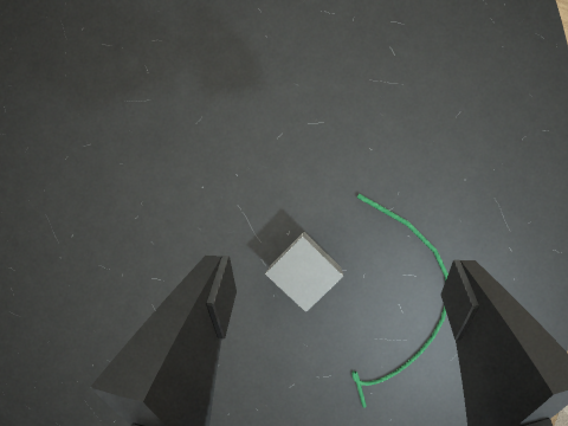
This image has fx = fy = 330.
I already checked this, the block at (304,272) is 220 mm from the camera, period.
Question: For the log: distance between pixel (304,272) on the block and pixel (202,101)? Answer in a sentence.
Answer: I get 154 mm.

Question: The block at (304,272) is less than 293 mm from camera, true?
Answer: Yes.

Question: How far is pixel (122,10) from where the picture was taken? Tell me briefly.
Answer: 251 mm.

